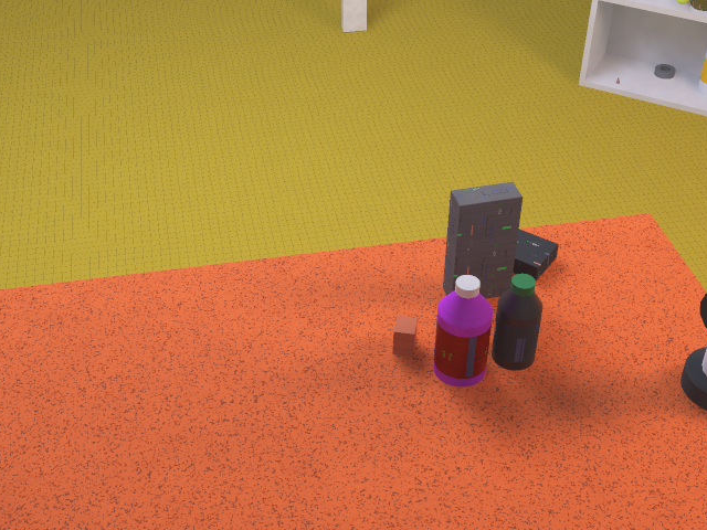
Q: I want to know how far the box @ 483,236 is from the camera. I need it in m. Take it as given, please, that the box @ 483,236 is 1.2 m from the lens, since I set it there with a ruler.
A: 1.2
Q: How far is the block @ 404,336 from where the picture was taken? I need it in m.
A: 1.17
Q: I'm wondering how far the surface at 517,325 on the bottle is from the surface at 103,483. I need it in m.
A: 0.46
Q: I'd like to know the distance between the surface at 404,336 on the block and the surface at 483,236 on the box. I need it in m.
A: 0.15
